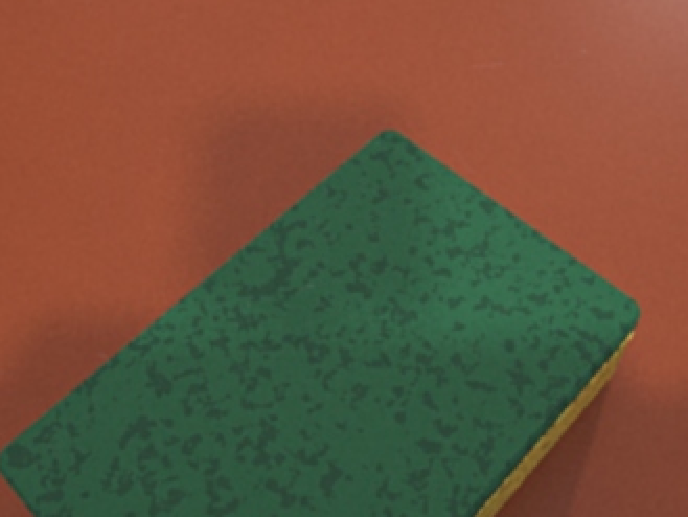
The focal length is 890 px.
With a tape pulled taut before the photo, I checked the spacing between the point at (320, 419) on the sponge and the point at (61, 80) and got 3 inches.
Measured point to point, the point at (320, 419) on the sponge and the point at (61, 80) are 3 inches apart.
